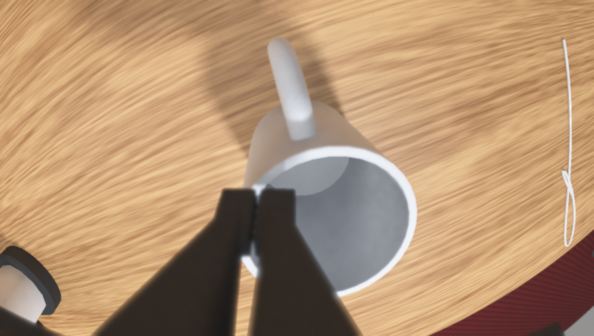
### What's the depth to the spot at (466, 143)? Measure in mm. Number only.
195

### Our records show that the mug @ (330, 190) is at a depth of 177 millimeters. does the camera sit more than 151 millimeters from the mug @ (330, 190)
yep

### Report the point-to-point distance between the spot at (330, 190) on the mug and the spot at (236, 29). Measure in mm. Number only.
110

